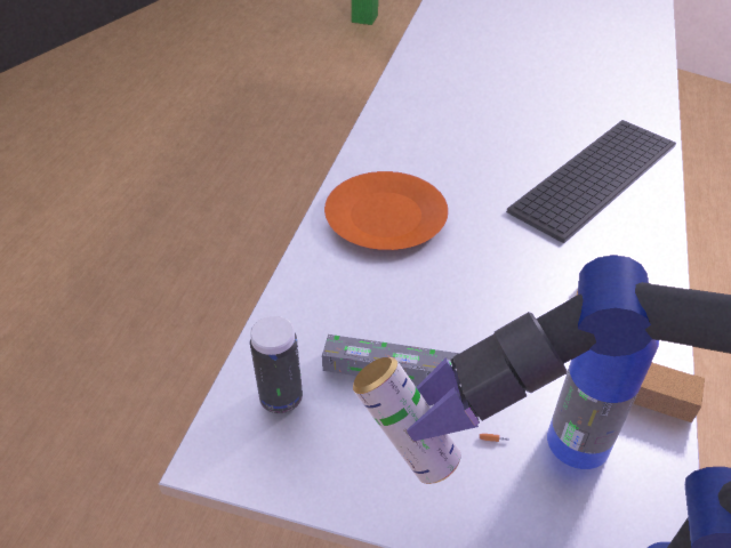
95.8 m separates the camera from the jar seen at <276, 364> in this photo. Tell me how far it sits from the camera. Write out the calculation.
95.8 m can't be right, so I'll go by the picture.
Real size ≈ 6.2 cm
Edge pixels: (253, 367), (299, 362)
Size in the image = √((299 - 253)² + (367 - 362)²) = 46 px
Focal length ≈ 700 px
Distance = focal length · real size / size in the image = 700 · 6.2 / 46 = 94.3 cm
